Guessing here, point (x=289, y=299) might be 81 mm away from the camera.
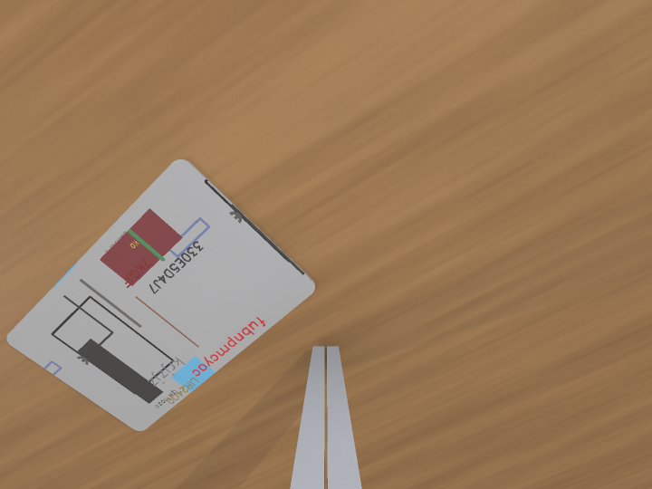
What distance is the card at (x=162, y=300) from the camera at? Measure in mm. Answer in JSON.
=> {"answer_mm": 126}
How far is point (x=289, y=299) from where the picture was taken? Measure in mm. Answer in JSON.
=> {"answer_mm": 127}
